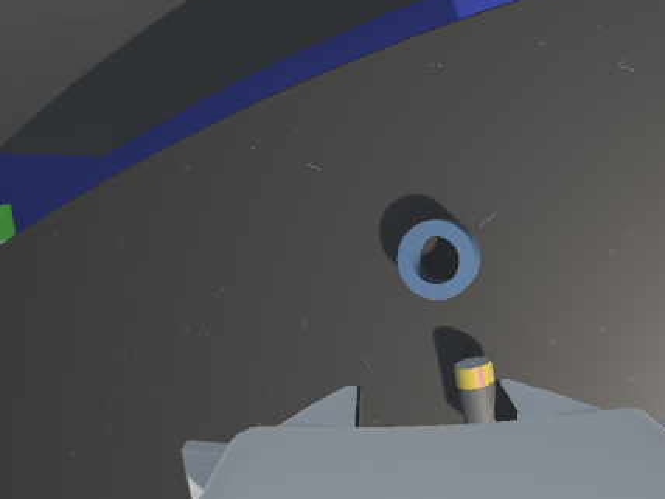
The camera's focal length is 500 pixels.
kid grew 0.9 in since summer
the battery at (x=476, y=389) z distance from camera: 12.3 in
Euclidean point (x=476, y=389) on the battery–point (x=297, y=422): 8.9 in
